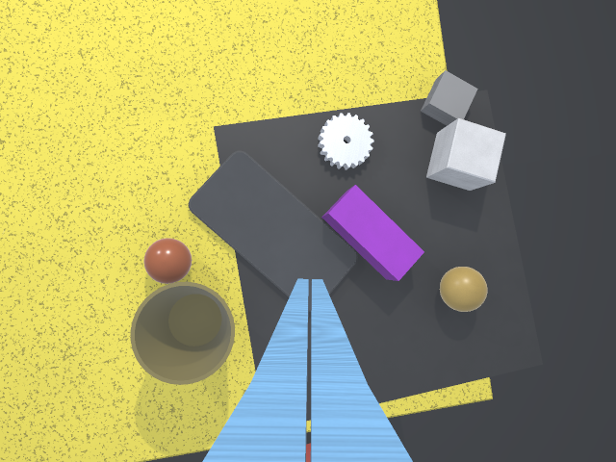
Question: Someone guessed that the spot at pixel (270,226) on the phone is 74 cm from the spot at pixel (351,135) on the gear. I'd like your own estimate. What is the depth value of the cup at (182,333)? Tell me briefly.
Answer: Roughly 38.9 cm.

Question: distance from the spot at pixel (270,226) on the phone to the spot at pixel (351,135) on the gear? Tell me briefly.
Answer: About 11.7 cm, straight-line.

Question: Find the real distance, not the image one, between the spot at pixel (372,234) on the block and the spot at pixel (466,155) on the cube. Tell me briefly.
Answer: My estimate is 11.2 cm.

